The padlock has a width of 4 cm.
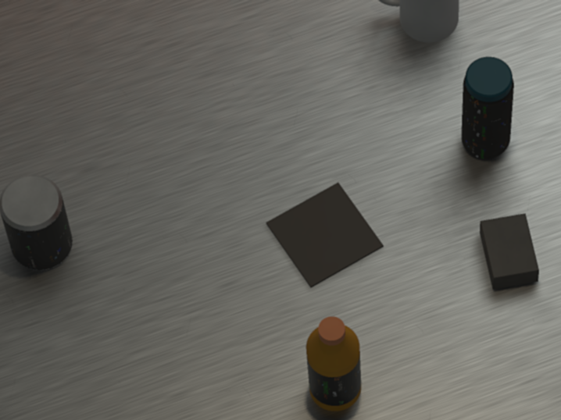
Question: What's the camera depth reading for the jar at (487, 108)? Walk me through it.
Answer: Physical size: about 5.8 cm
Edges: (463, 106), (512, 108)
Apparent size = sqrt((512 - 463)^2 + (108 - 106)^2) = 49 px
Focal length: about 2670 px
Depth = focal length * physical size / apparent size = 2670 * 5.8 / 49 = 316.0 cm
